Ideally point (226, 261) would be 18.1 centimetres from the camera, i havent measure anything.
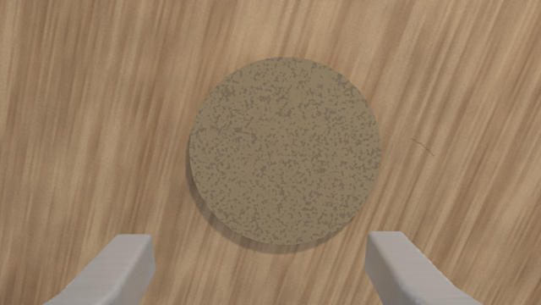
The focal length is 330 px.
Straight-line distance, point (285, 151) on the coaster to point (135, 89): 8.5 centimetres.
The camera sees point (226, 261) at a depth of 19.2 centimetres.
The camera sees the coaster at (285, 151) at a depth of 17.5 centimetres.
